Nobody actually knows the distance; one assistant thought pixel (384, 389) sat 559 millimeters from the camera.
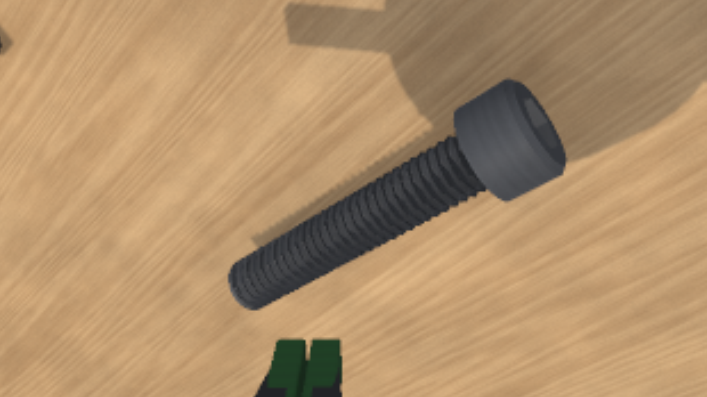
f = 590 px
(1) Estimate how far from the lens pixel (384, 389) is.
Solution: That's 267 millimeters.
